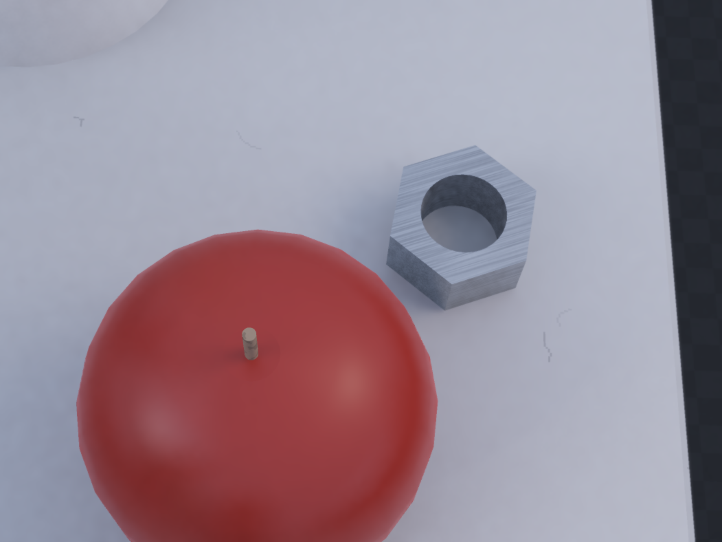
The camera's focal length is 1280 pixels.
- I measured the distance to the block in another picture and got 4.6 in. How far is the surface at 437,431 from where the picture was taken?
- 11.7 in
